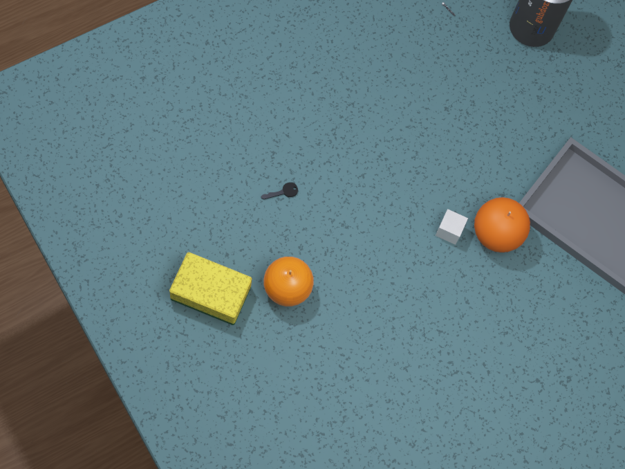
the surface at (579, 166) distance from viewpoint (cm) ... 159
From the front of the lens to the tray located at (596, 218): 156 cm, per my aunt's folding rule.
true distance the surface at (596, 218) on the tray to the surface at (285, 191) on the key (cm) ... 42
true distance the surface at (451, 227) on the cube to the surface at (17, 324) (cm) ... 112
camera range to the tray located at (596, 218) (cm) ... 156
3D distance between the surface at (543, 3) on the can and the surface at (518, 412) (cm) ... 54
